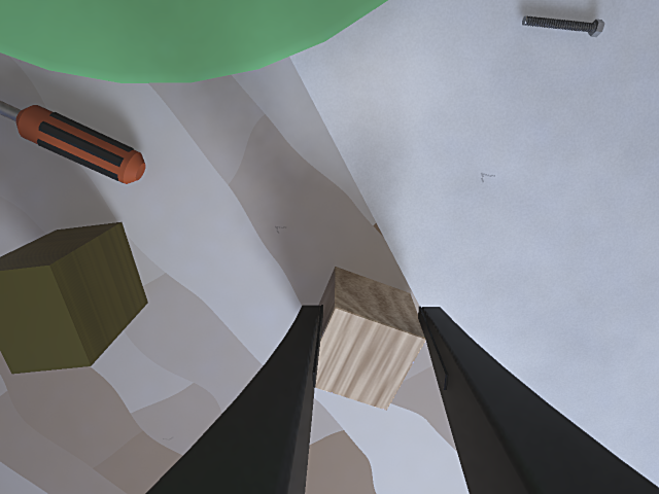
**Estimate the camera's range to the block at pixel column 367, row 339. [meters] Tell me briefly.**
0.144 metres from the camera.

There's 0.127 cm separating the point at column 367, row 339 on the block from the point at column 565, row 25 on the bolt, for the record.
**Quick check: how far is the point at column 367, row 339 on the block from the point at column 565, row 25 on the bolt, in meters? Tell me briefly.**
Roughly 0.127 metres. The 0.127 cm figure must have the wrong number or unit.

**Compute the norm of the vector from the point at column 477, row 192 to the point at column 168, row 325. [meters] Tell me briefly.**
Somewhere around 0.147 metres.

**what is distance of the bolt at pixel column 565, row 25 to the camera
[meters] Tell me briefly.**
Looks like 0.135 metres.

